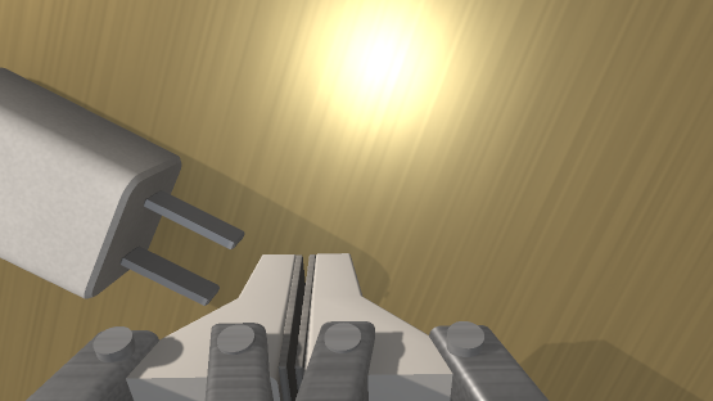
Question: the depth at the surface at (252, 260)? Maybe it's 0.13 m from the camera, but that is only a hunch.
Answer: Approx. 0.117 m.

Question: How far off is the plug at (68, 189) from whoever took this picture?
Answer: Approx. 0.092 m.

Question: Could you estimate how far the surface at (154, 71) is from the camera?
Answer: Approx. 0.108 m.

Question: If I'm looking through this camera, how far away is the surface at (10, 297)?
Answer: Approx. 0.125 m.

